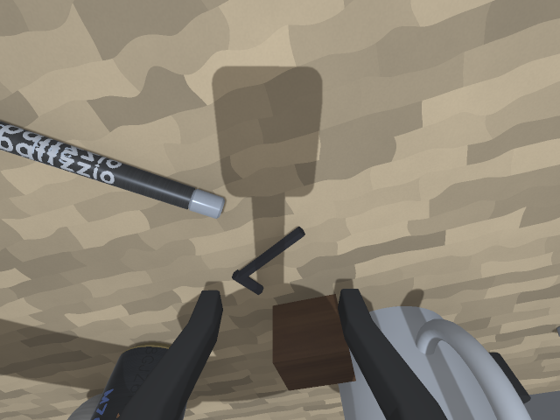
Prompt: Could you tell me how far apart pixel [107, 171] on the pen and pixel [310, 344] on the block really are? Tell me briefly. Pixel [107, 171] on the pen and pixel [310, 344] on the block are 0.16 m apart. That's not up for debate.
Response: Straight-line distance, pixel [107, 171] on the pen to pixel [310, 344] on the block: 0.16 m.

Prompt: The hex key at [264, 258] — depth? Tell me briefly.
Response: The hex key at [264, 258] has a depth from the camera of 0.171 m.

